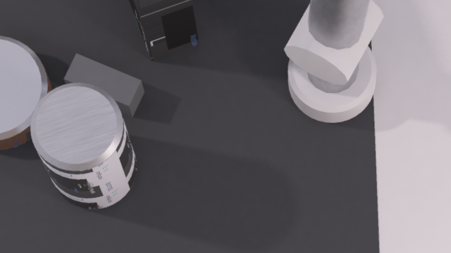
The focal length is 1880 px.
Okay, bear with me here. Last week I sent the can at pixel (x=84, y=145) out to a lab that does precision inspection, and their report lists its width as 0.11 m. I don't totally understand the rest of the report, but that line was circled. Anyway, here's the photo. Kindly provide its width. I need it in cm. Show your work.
Real size = 11.0 cm, as given
There's nothing to calculate: the width is 11.0 cm.
